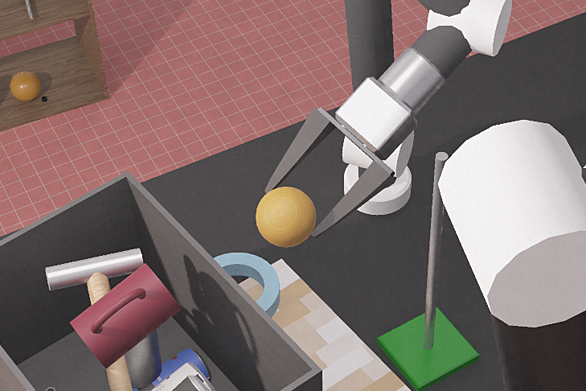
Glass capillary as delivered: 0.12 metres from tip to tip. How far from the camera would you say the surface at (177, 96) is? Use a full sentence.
The camera is separated from the surface at (177, 96) by 3.132 metres.
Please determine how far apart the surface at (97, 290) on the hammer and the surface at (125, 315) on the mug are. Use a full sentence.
In the real scene, the surface at (97, 290) on the hammer and the surface at (125, 315) on the mug are separated by 0.059 metres, point to point.
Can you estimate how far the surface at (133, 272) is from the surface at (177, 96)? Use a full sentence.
From the surface at (177, 96) to the surface at (133, 272) it is 1.651 metres.
